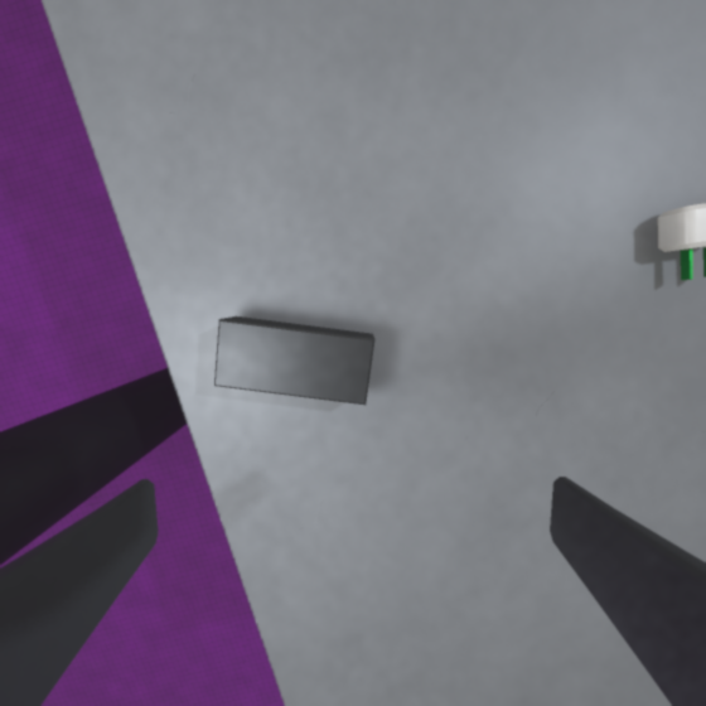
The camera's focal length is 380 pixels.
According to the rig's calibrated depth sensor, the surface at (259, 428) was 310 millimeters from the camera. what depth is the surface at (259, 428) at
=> Using the given value, 310 millimeters.
